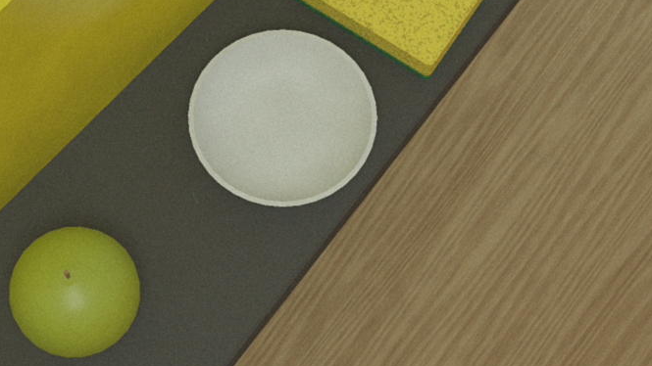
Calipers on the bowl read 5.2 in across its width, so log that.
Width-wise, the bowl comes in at 5.2 in.
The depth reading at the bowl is 45.4 in.
